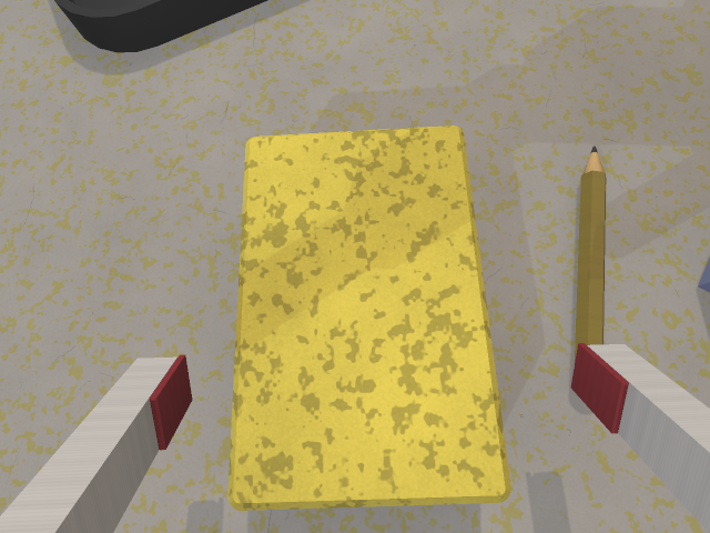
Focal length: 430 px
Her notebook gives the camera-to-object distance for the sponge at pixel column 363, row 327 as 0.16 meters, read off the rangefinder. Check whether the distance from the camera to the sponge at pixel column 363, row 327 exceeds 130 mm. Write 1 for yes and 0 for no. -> 1
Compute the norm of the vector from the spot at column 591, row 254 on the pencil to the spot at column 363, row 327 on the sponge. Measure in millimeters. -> 121
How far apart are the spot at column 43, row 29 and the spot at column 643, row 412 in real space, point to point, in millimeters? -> 378
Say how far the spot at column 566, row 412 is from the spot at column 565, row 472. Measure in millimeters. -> 25
